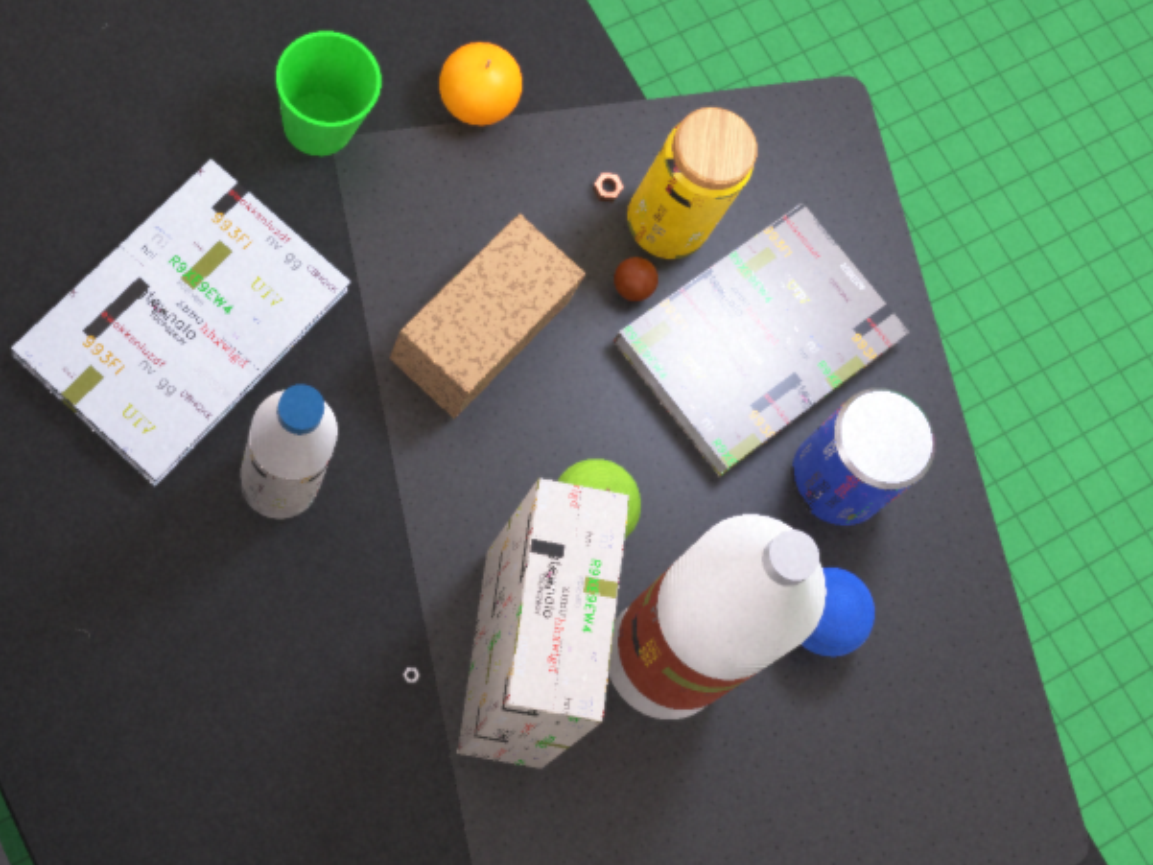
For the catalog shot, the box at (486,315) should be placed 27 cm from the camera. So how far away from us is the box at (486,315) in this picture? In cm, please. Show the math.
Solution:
Real size ≈ 14.1 cm
Edge pixels: (419, 383), (556, 246)
Size in the image = √((556 − 419)² + (383 − 246)²) = 194 px
Focal length ≈ 2170 px
Distance from the camera = focal length × real size ÷ size in the image = 2170 × 14.1 ÷ 194 = 157.7 cm
